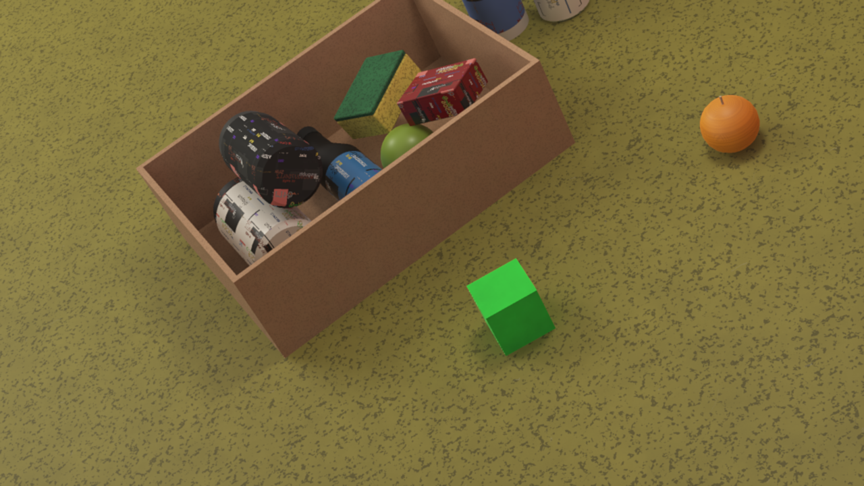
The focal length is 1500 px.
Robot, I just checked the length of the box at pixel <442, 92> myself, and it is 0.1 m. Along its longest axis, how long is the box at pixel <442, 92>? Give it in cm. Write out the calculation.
Actual span = 10.0 cm (your figure)
There's nothing to calculate: the length is 10.0 cm.
